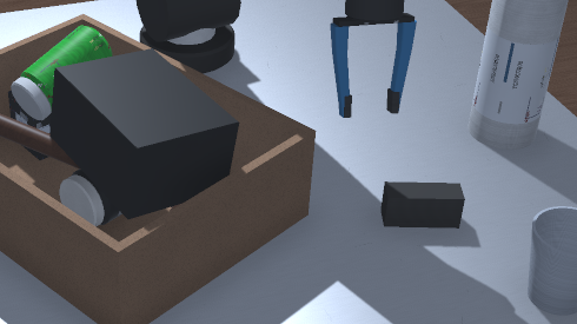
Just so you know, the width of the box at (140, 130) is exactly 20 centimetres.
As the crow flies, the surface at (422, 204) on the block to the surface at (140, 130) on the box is 37 centimetres.
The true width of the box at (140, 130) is 20 centimetres.
